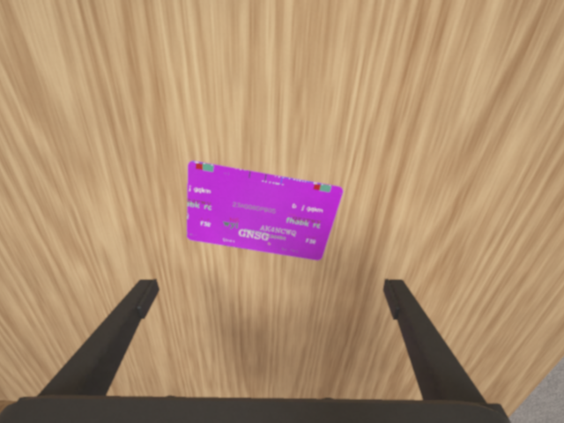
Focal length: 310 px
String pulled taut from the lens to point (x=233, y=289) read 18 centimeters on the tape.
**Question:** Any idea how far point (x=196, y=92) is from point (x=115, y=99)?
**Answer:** It comes to 3.3 centimeters.

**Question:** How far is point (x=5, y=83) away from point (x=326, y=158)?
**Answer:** I get 13.2 centimeters.

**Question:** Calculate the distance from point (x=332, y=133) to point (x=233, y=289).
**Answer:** It comes to 10.5 centimeters.

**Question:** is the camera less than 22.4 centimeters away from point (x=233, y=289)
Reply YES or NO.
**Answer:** YES

